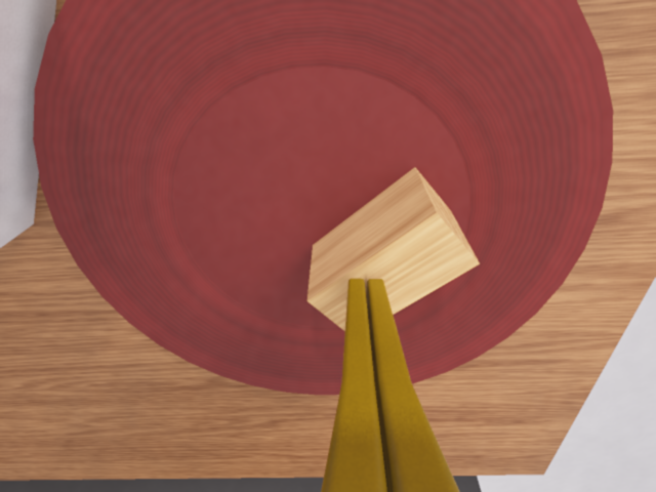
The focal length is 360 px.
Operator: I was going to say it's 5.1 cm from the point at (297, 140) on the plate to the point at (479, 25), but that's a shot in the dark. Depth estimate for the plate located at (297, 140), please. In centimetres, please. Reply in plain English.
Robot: Roughly 14.7 centimetres from the viewpoint.
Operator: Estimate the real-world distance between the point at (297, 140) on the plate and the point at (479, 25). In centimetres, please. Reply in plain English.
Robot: It comes to 7.5 centimetres.
